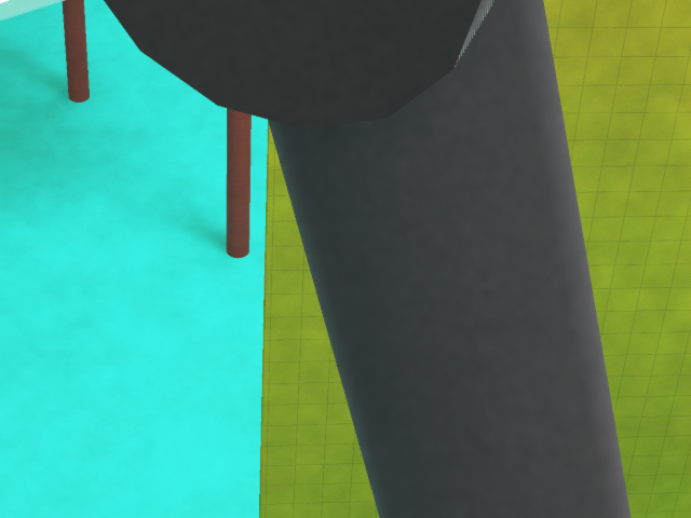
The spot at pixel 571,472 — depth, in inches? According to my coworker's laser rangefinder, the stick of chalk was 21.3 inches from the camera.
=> 20.2
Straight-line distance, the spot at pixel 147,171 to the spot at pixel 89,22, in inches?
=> 14
